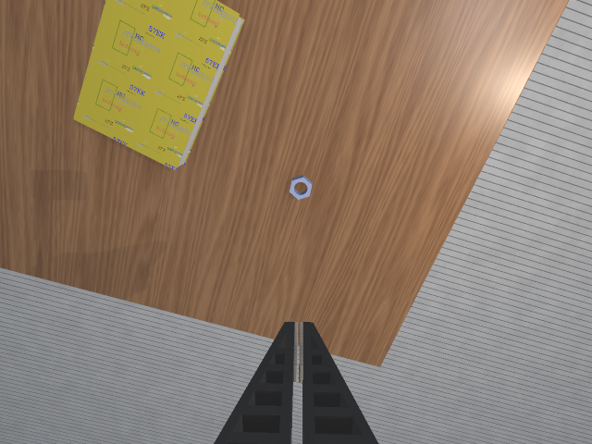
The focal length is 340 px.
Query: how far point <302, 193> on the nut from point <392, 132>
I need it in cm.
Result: 13.1 cm.
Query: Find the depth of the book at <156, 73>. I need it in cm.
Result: 36.3 cm.
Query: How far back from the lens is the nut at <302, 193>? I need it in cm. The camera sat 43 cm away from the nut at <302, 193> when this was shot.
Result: 43 cm.
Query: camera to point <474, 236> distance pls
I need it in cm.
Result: 111.3 cm.
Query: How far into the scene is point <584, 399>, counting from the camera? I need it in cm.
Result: 135.6 cm.
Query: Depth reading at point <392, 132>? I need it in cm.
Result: 40.9 cm.
